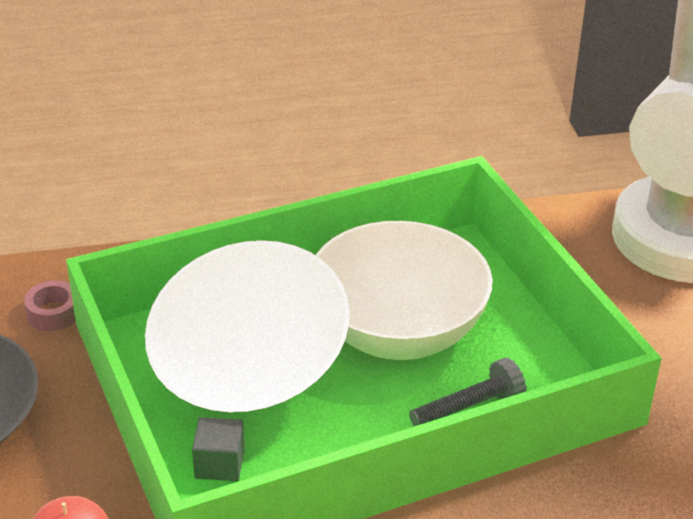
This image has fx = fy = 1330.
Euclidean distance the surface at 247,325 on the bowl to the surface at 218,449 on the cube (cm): 13.4
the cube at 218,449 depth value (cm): 101.8
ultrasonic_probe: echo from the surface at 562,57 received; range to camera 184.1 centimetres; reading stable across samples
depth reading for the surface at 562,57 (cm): 184.1
